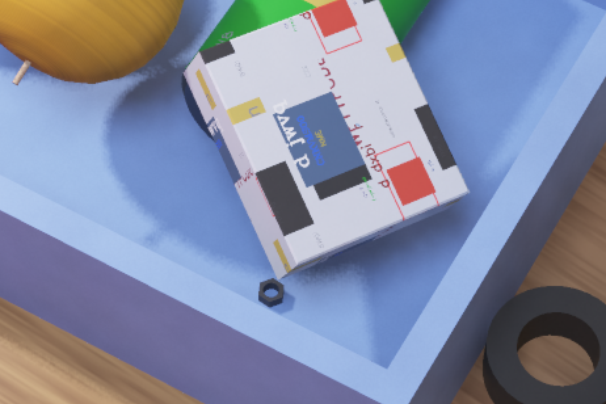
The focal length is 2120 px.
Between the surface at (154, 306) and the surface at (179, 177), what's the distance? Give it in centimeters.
11 centimeters
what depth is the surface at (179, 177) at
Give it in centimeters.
87 centimeters
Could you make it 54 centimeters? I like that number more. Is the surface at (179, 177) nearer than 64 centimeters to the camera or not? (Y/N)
N
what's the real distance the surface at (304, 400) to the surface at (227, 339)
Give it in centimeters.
4 centimeters
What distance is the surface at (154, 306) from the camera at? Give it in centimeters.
78 centimeters
